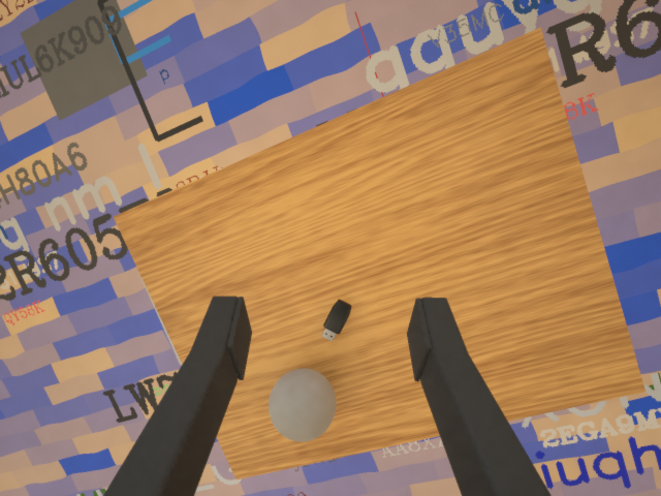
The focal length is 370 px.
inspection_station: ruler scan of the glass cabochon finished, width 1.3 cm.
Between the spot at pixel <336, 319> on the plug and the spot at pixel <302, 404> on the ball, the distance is 5.4 cm.
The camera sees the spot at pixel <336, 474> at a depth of 26.6 cm.
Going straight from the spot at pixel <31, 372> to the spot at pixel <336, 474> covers 25.3 cm.
